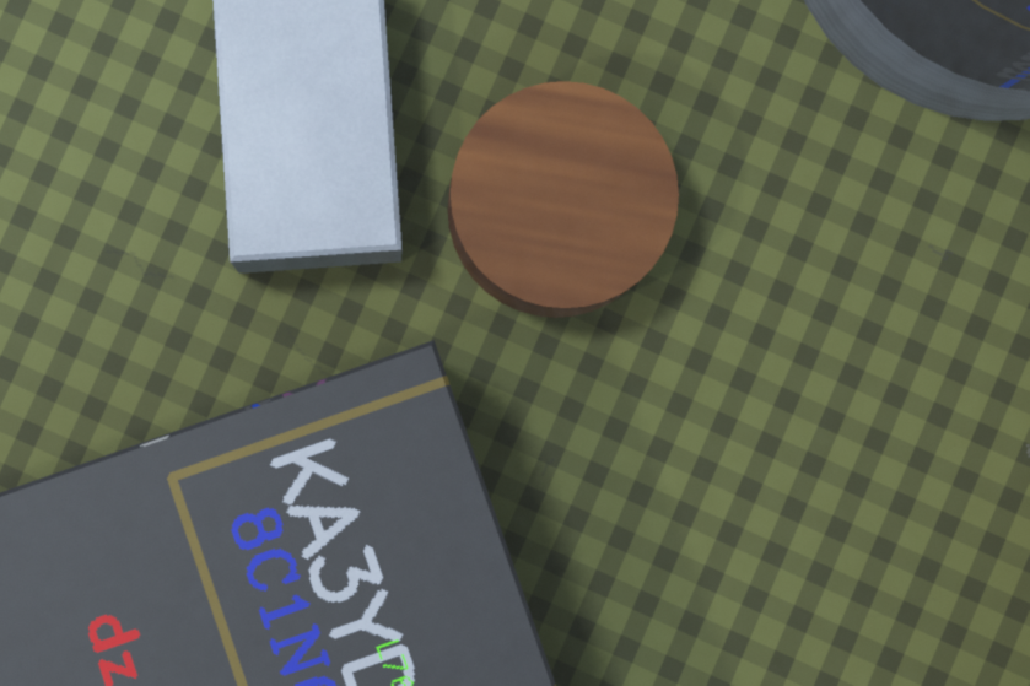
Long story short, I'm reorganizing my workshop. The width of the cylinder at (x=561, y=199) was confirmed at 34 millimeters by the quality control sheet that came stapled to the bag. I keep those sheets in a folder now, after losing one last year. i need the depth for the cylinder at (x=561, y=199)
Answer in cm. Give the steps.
True size ~ 3.4 cm, as given
Edges: (476, 282), (644, 115)
Size in pixels = sqrt((644 - 476)**2 + (282 - 115)**2) = 237 px
Focal length ~ 2540 px
Distance from the camera = focal length * true size / size in pixels = 2540 * 3.4 / 237 = 36.4 cm
